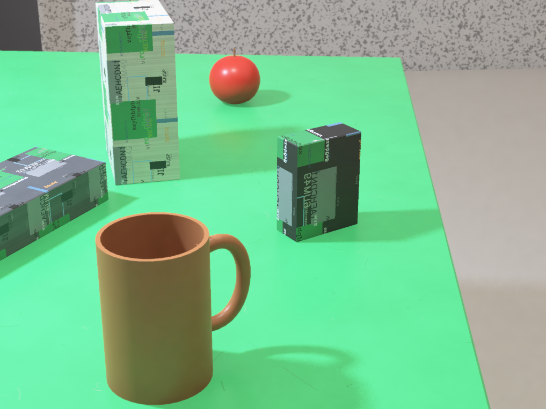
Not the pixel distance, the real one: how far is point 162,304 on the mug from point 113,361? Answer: 0.059 meters
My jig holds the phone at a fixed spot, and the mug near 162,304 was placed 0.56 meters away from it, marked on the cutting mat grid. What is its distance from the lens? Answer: 0.56 meters
